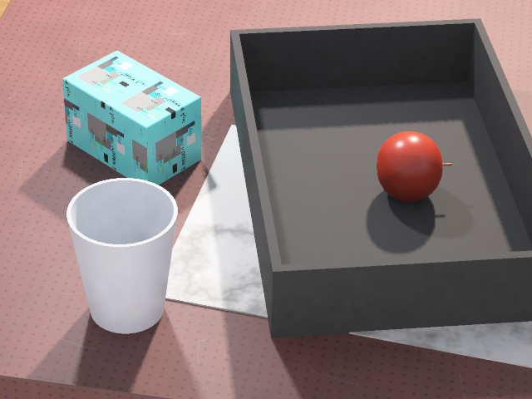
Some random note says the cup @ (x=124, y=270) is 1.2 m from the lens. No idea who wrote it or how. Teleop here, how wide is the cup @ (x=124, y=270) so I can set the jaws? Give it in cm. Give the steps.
Distance: about 123.9 cm
Edge pixels: (79, 266), (173, 243)
Size in pixels = sqrt((173 - 79)^2 + (266 - 243)^2) = 97 px
Focal length: about 1500 px
Real size = distance * size in pixels / focal length = 123.9 * 97 / 1500 = 8.0 cm
